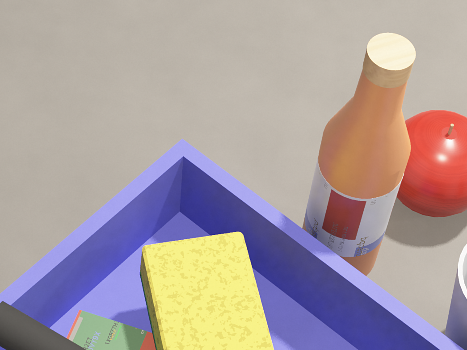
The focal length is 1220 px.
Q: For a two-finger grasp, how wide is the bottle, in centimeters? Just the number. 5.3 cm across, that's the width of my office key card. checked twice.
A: 5.9
